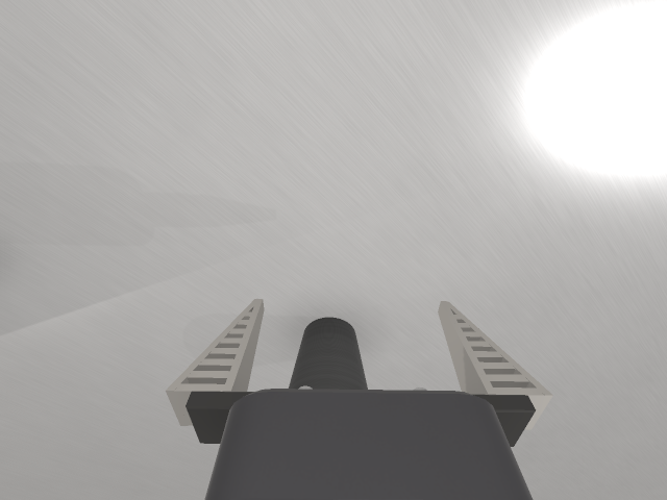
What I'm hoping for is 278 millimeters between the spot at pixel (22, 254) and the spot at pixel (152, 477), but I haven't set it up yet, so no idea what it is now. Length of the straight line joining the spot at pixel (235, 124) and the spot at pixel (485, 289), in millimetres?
219mm
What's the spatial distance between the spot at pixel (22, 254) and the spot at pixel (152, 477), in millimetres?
367mm
